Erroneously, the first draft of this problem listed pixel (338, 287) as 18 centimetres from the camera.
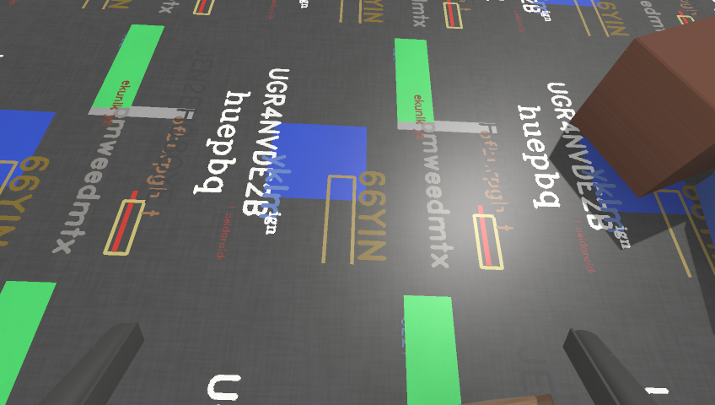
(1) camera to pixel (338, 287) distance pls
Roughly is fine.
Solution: 16 centimetres
